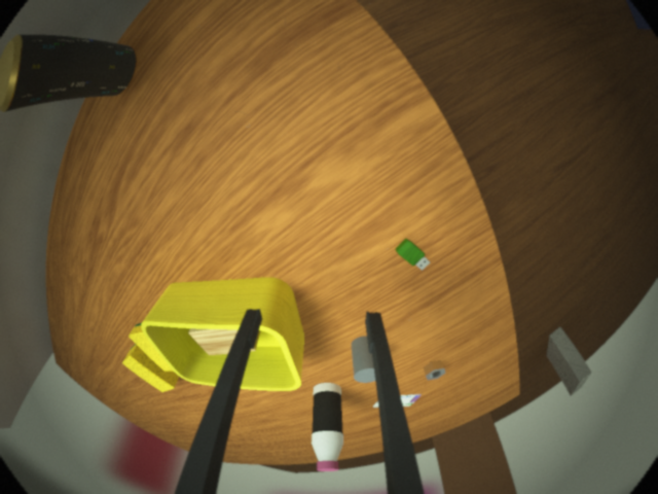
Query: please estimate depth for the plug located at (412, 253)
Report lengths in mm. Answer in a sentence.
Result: The plug located at (412, 253) is at a depth of 223mm.
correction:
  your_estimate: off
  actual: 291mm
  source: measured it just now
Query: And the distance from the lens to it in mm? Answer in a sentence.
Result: The scene depth at the plug located at (412, 253) is 291mm.
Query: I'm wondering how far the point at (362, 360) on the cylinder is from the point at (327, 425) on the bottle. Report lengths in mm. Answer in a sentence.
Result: Going straight from the point at (327, 425) on the bottle to the point at (362, 360) on the cylinder covers 175mm.
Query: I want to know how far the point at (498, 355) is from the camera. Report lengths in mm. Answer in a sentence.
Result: Seen from the camera, the point at (498, 355) lies at a depth of 449mm.
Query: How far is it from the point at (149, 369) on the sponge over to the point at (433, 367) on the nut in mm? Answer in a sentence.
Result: The Euclidean distance from the point at (149, 369) on the sponge to the point at (433, 367) on the nut measures 619mm.
